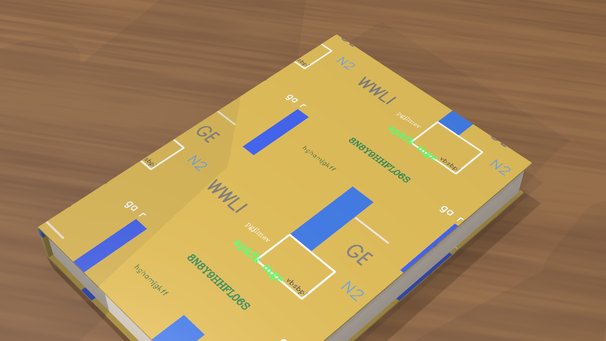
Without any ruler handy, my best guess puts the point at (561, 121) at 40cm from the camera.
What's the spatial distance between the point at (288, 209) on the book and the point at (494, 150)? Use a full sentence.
The segment joining the point at (288, 209) on the book and the point at (494, 150) has a length of 9.4cm.
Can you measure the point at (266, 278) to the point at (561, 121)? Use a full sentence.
Measured in 3D, the distance from the point at (266, 278) to the point at (561, 121) is 17.3cm.
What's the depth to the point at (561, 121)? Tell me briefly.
The depth of the point at (561, 121) is 45.4cm.
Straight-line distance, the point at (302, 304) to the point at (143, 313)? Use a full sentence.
Taking depth into account, the point at (302, 304) and the point at (143, 313) are 5.9cm apart.
